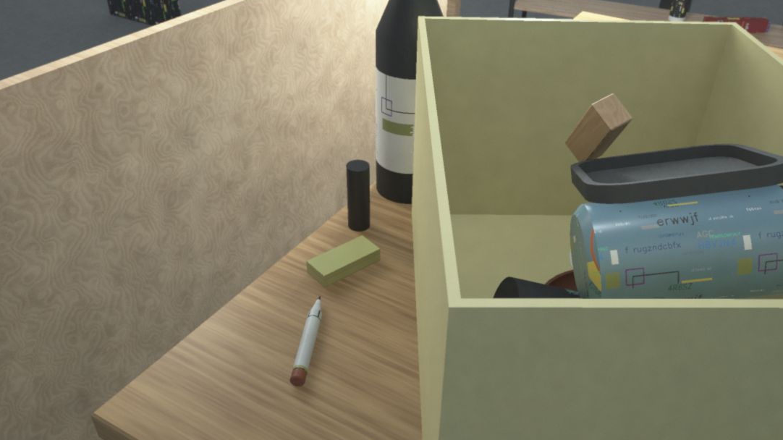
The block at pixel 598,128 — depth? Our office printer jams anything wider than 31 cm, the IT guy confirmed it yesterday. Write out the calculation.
Actual span ≈ 3.0 cm
Opposite edges: (583, 116), (613, 141)
Span in the image = √((613 − 583)² + (141 − 116)²) = 39 px
Focal length ≈ 670 px
Distance = focal length × actual span ÷ span in the image = 670 × 3.0 ÷ 39 = 51.5 cm
